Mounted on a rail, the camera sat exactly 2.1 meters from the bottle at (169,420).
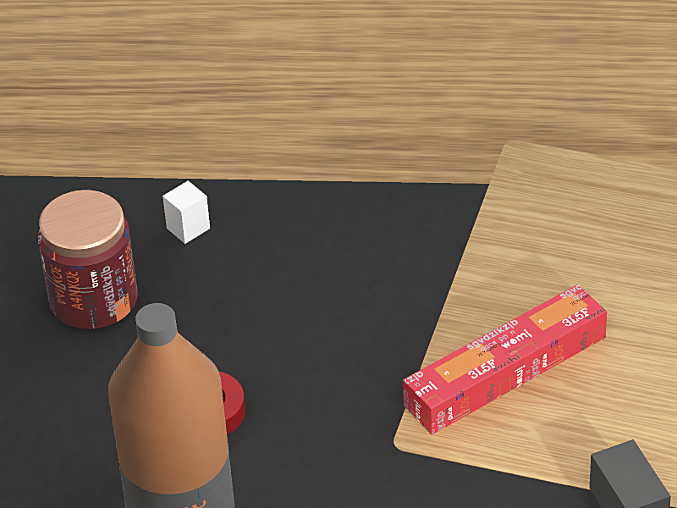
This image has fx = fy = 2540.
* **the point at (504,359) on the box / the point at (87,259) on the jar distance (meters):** 0.4
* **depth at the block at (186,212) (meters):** 2.6
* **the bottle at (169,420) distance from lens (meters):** 2.1
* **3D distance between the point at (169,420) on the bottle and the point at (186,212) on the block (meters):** 0.5
